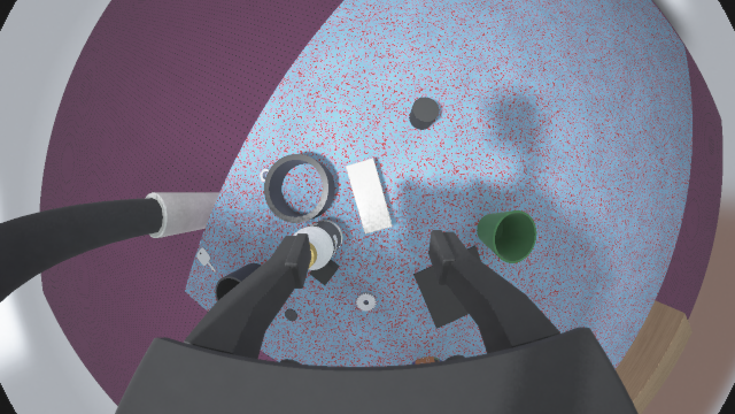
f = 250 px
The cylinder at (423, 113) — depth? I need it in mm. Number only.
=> 315
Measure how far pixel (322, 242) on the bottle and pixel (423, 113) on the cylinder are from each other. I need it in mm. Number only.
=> 208
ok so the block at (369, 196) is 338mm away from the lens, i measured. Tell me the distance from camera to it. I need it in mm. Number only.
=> 338
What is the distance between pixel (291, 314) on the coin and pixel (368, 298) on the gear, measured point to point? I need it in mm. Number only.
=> 134
